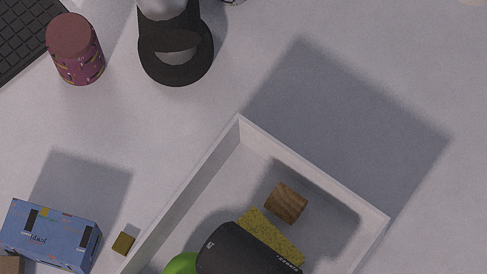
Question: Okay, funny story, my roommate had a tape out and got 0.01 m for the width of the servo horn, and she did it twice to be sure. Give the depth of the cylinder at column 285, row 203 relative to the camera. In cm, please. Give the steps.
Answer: Physical size ~ 5.3 cm
Opposite edges: (270, 193), (300, 214)
Apparent size = sqrt((300 - 270)**2 + (214 - 193)**2) = 37 px
Focal length ~ 1250 px
Distance from the camera = focal length * physical size / apparent size = 1250 * 5.3 / 37 = 179.1 cm
